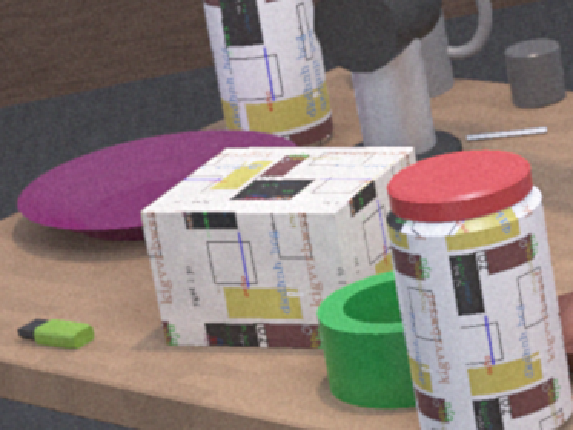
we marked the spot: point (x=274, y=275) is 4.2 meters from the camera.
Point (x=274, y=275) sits 4.2 meters from the camera.
